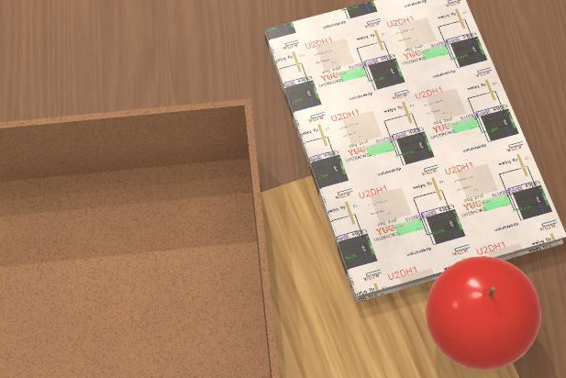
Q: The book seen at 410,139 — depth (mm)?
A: 813 mm.
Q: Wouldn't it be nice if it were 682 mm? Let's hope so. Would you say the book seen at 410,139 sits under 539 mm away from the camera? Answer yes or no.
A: No.
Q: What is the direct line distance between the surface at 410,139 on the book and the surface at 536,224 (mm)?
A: 99 mm.
